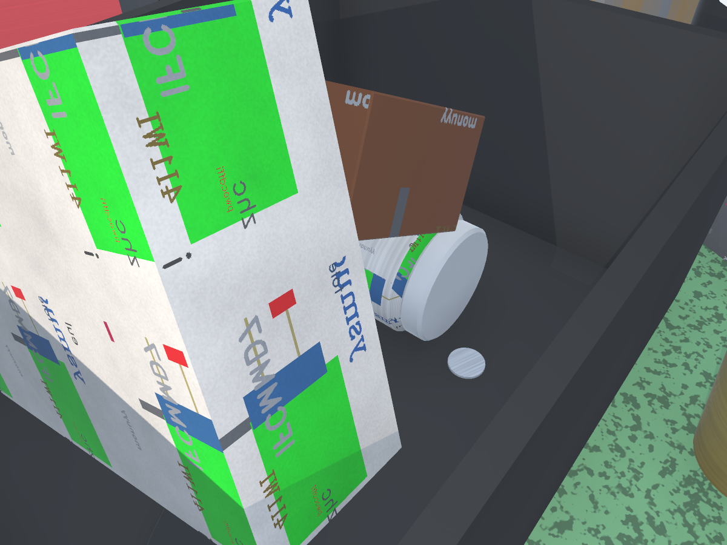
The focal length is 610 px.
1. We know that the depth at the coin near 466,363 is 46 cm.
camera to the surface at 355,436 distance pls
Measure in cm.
24.4 cm
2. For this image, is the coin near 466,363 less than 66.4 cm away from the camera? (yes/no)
yes
